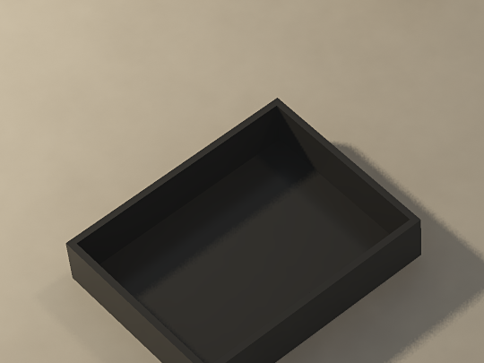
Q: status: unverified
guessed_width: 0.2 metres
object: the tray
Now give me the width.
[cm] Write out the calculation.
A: Distance from the camera ~ 217.3 cm
Opposite edges: (130, 332), (356, 165)
Apparent size = sqrt((356 - 130)**2 + (332 - 165)**2) = 281 px
Focal length ~ 2610 px
Physical size = distance from the camera * apparent size / focal length = 217.3 * 281 / 2610 = 23.4 cm
